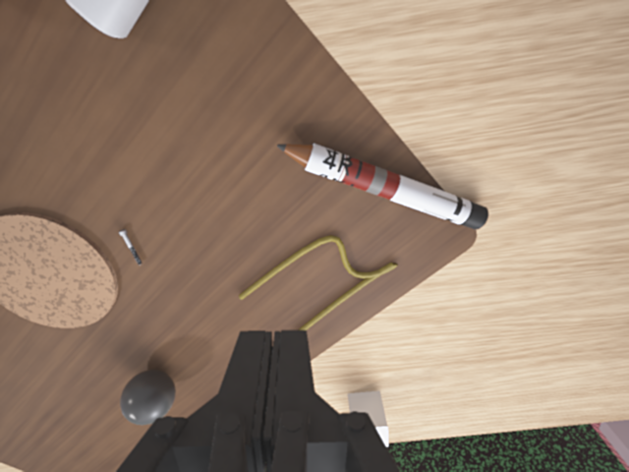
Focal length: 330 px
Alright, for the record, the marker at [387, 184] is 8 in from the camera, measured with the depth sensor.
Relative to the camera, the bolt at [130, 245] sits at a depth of 9.3 in.
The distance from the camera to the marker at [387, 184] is 8 in.
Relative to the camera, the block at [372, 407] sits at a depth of 11.9 in.
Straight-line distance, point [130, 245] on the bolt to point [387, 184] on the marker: 7.3 in.
